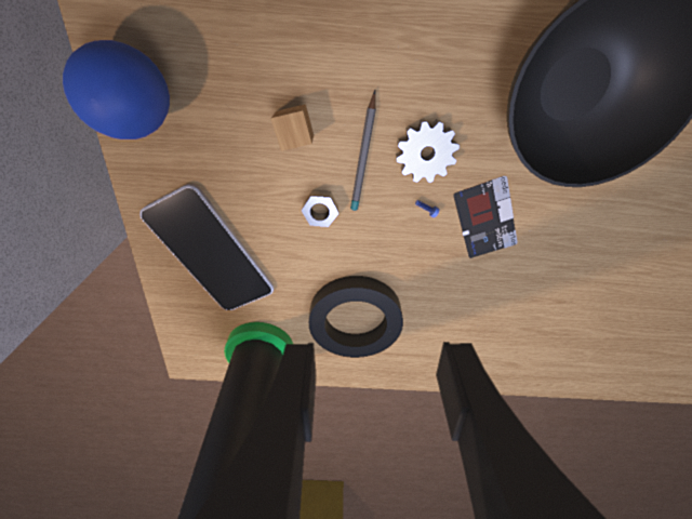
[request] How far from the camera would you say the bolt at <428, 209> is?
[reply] 14.7 inches
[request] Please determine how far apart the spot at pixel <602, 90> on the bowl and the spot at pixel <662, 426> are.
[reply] 88.5 inches
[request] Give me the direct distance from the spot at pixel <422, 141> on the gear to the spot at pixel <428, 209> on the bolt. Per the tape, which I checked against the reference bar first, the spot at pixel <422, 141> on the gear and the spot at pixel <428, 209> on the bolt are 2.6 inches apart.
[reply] 2.6 inches
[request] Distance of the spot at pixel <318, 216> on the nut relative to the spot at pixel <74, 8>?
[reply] 9.3 inches
